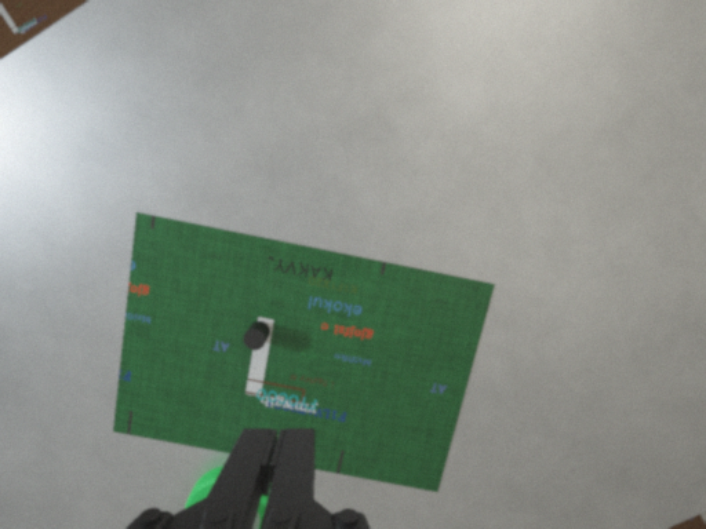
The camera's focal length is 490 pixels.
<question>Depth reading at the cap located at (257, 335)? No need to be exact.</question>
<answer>43 centimeters</answer>
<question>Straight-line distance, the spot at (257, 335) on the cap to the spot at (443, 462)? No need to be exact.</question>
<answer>22 centimeters</answer>
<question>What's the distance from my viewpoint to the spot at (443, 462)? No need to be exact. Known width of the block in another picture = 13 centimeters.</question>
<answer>48 centimeters</answer>
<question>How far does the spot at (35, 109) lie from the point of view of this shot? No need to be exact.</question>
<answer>41 centimeters</answer>
